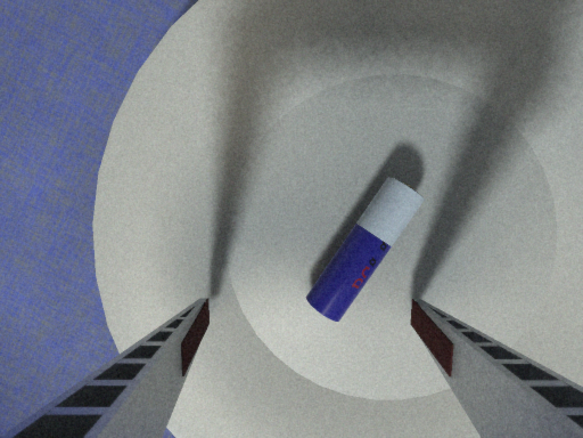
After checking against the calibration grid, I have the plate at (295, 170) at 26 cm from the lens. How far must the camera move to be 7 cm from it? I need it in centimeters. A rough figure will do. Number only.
19
